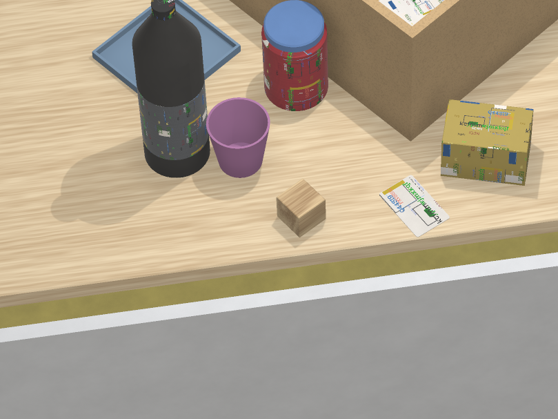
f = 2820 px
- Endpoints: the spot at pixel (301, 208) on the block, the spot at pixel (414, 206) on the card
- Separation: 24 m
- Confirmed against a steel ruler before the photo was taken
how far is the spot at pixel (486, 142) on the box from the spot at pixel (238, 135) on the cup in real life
The distance is about 0.34 m.

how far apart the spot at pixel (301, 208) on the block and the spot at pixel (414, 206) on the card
It looks closer to 0.16 m, so I'd double-check that 24 m.

